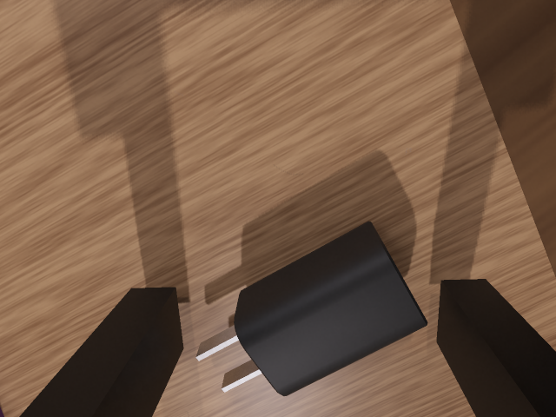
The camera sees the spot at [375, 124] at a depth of 10.9 centimetres.
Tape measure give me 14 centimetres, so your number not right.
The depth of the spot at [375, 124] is 14 centimetres.
